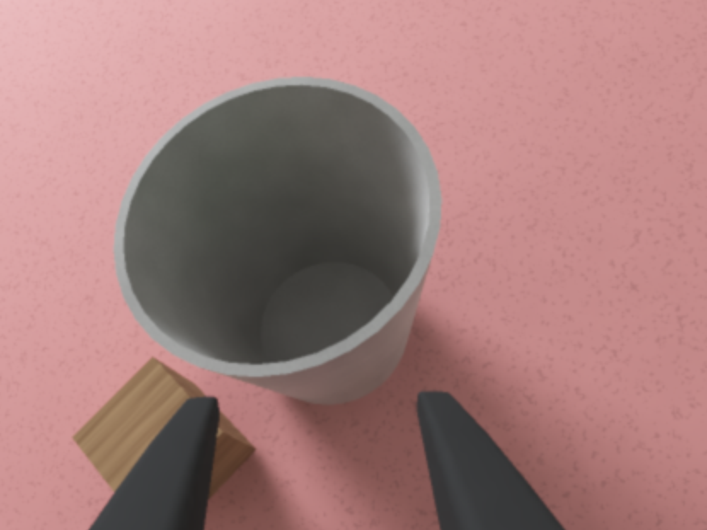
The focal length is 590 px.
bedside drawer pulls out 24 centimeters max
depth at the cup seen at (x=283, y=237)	23 centimeters
